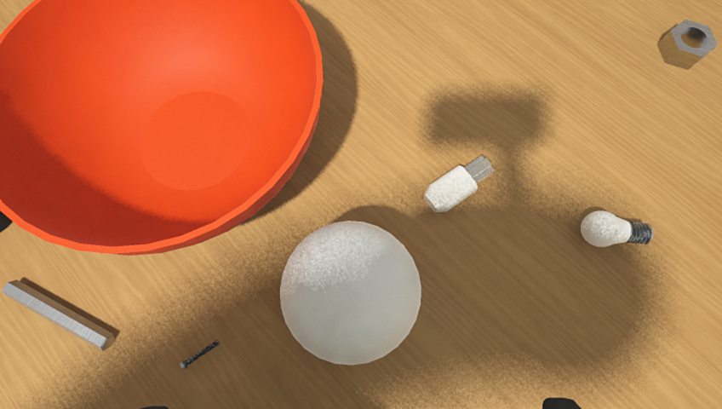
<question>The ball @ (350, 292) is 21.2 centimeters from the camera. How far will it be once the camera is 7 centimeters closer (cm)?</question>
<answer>14.2 centimeters.</answer>
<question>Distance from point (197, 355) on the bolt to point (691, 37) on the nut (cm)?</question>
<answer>45.3 centimeters.</answer>
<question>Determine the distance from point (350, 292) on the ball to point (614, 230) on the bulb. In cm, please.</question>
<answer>18.8 centimeters.</answer>
